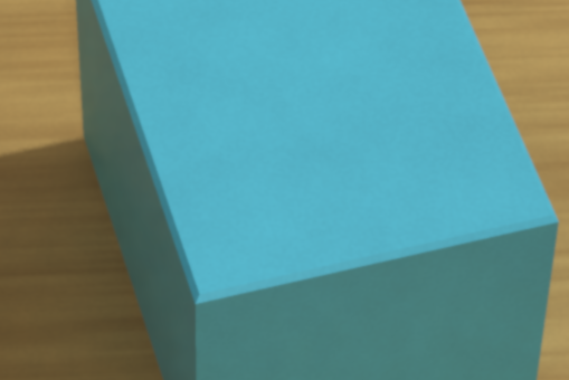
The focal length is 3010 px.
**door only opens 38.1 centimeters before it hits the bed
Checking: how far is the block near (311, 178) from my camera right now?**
approximately 48.3 centimeters

